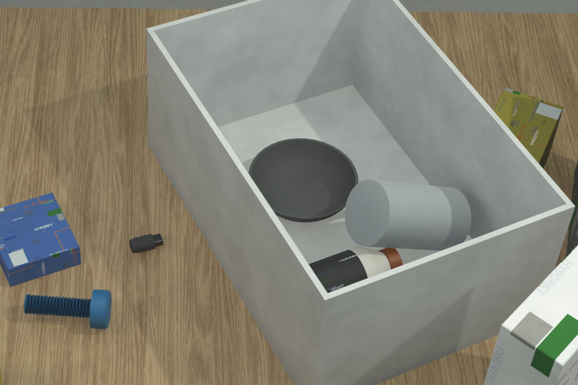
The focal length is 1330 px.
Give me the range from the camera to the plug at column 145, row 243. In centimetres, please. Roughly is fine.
135 centimeters, roughly.
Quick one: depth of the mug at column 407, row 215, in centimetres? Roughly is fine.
Looks like 128 centimeters.
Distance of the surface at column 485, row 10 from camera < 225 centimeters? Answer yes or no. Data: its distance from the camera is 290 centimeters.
No.
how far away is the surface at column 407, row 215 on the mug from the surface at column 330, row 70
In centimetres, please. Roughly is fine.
It comes to 28 centimeters.
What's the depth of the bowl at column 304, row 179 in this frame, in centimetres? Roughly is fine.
That's 142 centimeters.
